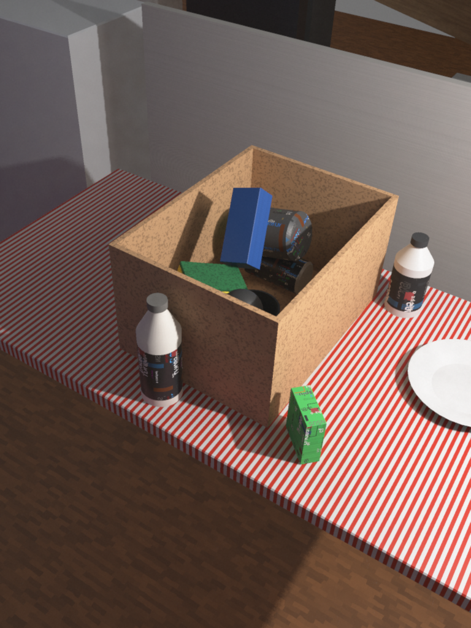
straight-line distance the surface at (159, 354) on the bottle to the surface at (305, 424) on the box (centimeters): 24
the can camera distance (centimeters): 125
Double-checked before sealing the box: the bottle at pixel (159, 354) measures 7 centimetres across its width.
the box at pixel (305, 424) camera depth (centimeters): 100
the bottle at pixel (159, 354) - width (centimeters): 7
